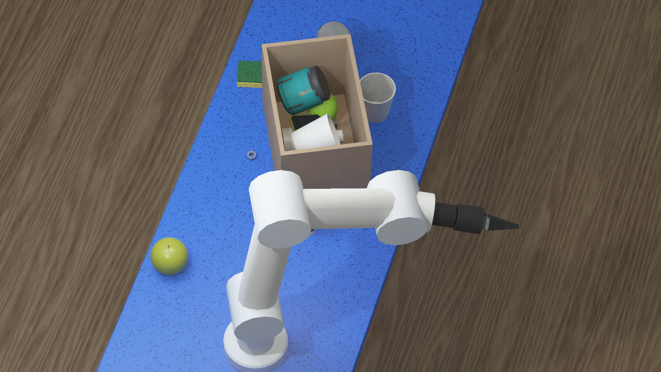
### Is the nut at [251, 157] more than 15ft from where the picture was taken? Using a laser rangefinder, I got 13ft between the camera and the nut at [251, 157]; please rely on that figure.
No

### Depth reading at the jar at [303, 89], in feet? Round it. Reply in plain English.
Depth: 13ft.

